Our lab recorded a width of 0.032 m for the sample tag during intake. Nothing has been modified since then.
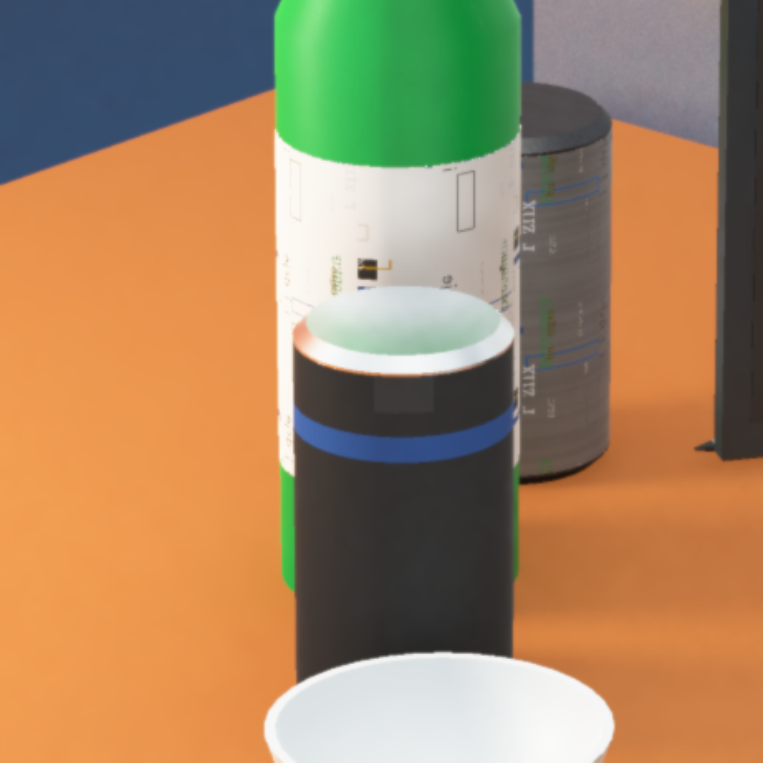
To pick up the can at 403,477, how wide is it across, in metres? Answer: 0.06 m
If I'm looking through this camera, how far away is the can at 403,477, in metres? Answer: 1.69 m
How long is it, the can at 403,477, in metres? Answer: 0.11 m
